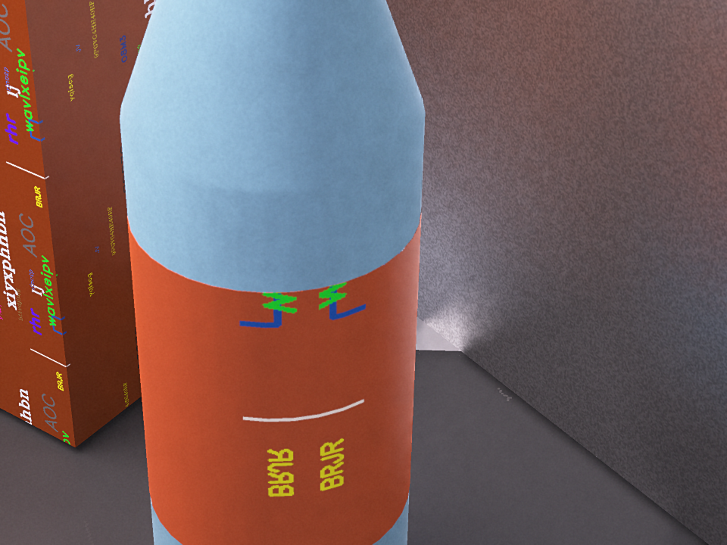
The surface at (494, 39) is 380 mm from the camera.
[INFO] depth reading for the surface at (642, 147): 352 mm
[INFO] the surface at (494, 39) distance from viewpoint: 380 mm
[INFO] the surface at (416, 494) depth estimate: 394 mm
